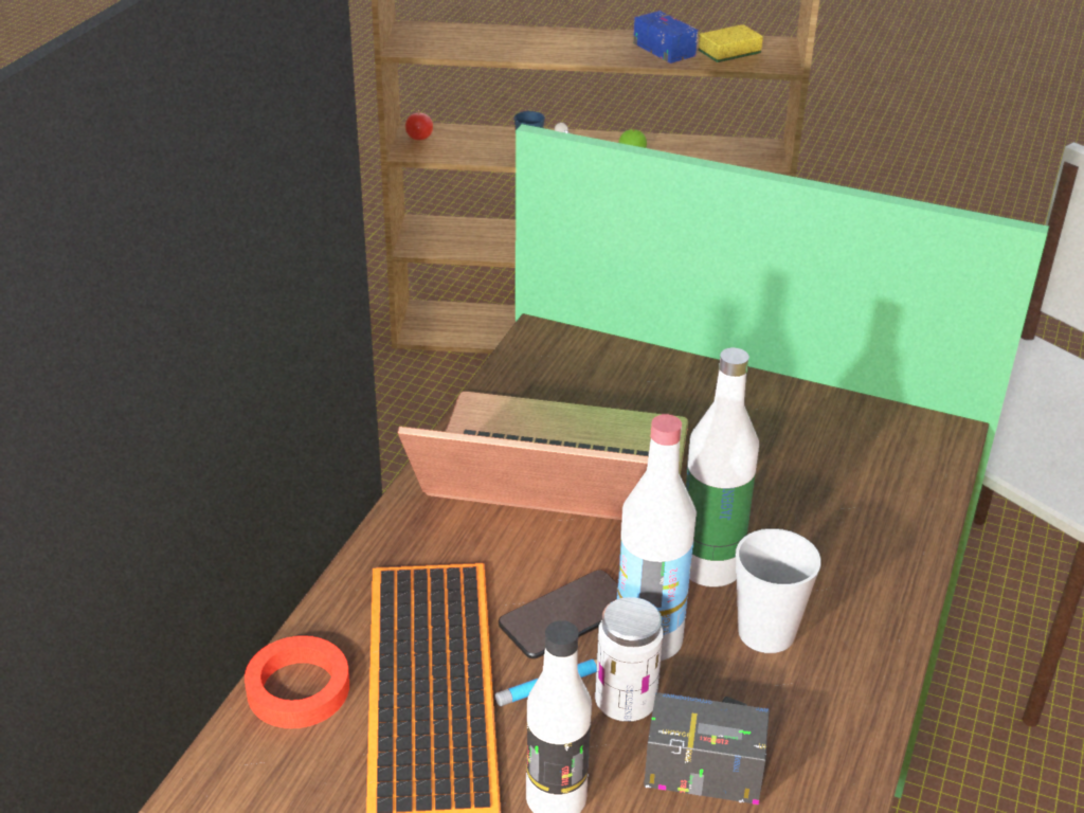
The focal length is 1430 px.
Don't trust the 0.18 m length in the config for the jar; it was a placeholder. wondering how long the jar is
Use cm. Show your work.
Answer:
Depth ≈ 147.9 cm
Edges: (623, 720), (633, 598)
Size in pixels = √((633 − 623)² + (720 − 598)²) = 122 px
True size = depth × size in pixels ÷ focal length = 147.9 × 122 ÷ 1430 = 12.6 cm
